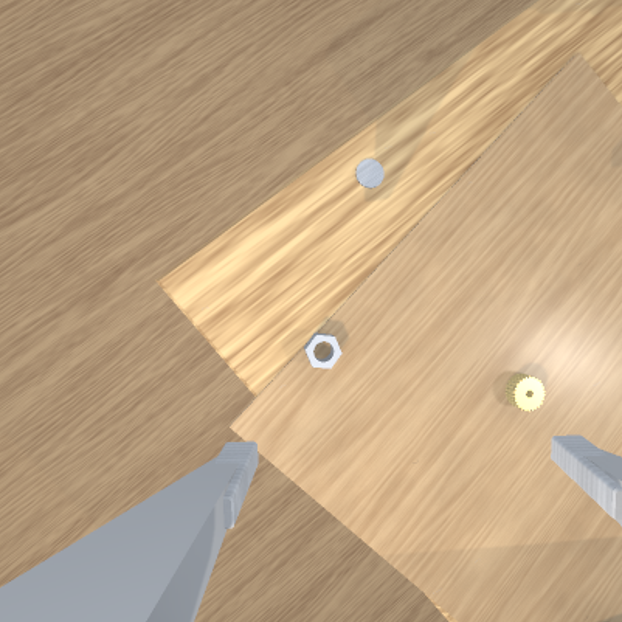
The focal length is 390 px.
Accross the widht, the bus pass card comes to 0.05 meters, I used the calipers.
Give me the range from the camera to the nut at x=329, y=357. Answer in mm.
239

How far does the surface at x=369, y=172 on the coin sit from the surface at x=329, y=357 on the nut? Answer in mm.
118

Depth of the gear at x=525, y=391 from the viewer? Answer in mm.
251

